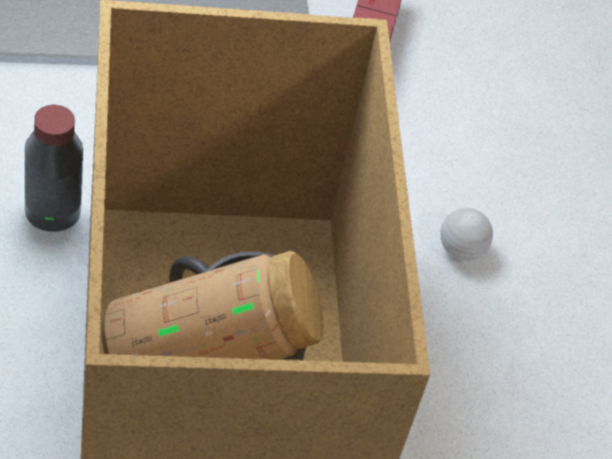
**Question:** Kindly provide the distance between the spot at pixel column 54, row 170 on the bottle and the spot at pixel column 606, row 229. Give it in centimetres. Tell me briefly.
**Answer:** It's about 46.4cm.

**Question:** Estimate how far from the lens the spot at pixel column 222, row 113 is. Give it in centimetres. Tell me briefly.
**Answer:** Depth: 114.2cm.

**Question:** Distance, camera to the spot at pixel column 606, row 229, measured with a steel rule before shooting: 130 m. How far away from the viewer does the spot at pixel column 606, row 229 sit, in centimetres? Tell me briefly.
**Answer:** It looks closer to 128.8cm, so I'd double-check that 130 m.

